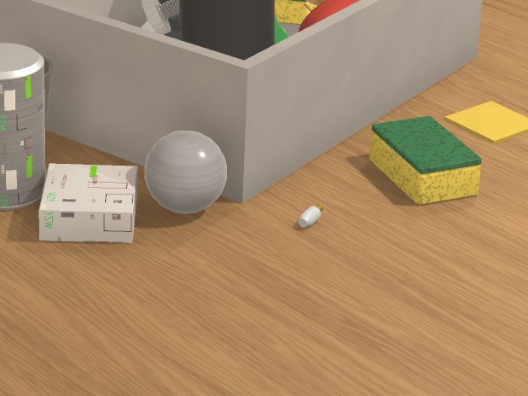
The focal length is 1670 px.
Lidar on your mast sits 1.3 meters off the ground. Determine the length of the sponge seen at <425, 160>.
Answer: 0.1 meters.
